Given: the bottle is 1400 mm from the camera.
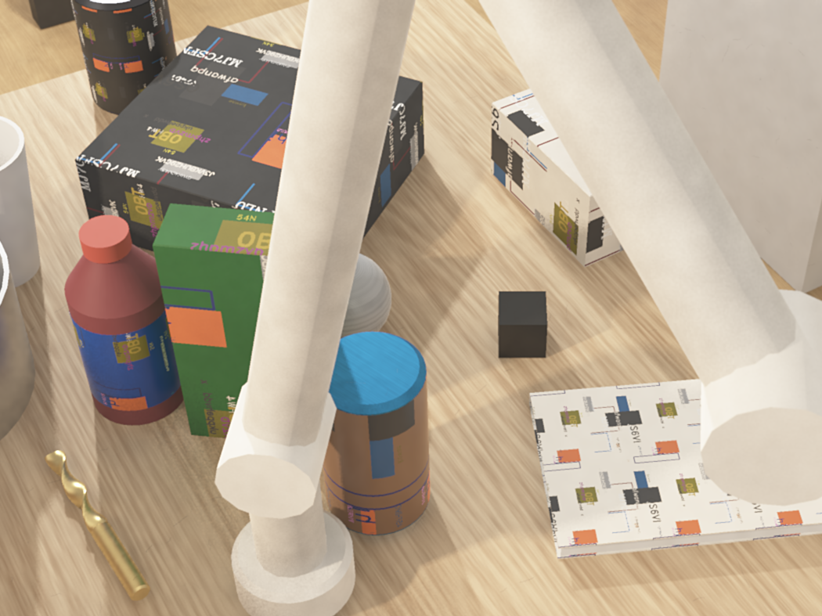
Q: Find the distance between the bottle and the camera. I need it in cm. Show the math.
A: Distance from the camera = 140.0 cm (your figure)
Answer: 140.0 cm
